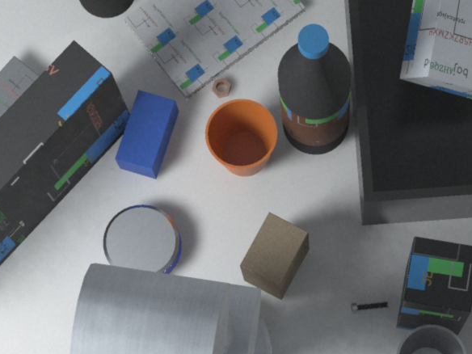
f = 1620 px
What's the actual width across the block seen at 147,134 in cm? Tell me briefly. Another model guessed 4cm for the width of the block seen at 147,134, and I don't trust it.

5cm wide.

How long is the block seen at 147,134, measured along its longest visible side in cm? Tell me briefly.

Around 9cm, longest side.

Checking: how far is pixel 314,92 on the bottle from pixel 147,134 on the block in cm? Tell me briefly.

Around 25cm.

